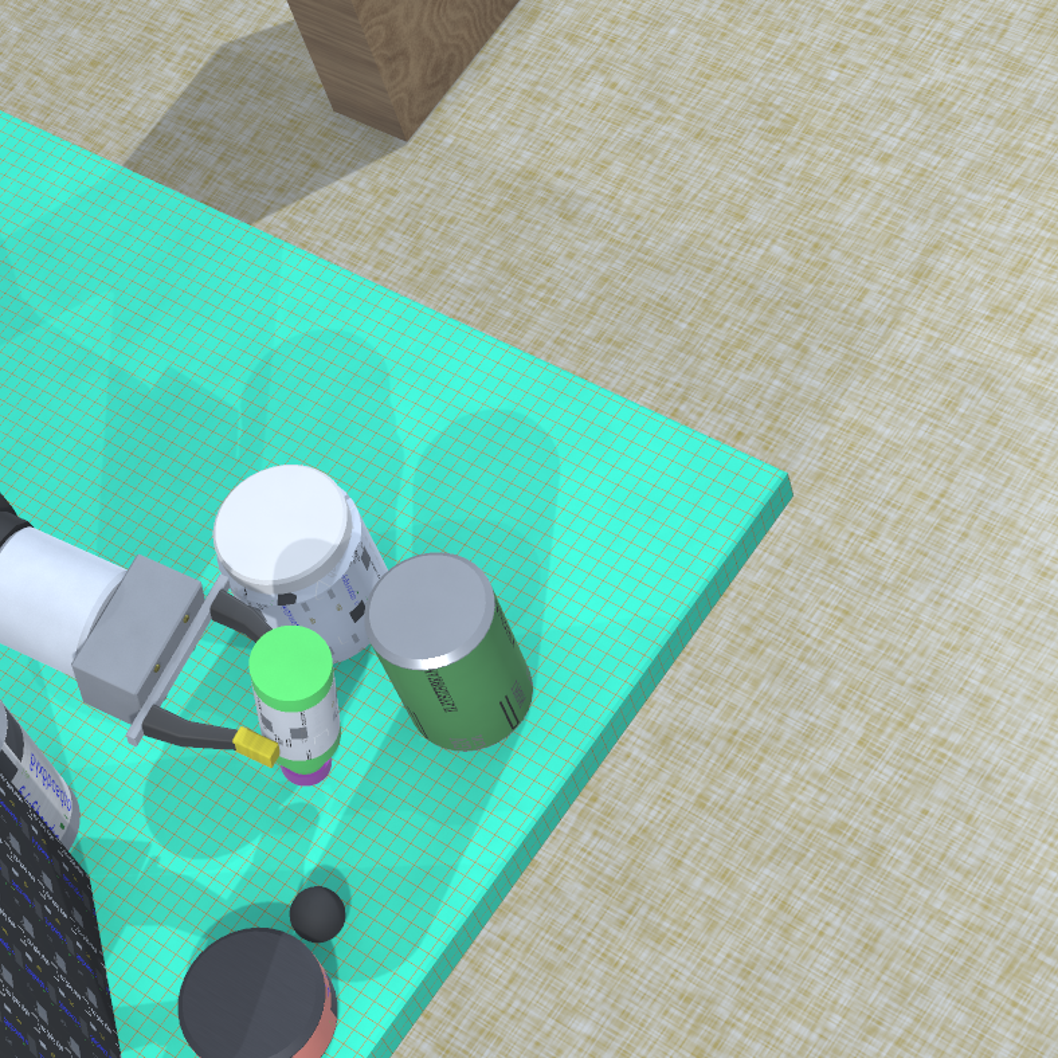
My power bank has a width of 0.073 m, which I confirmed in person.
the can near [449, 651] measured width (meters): 0.07
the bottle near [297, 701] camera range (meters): 1.5
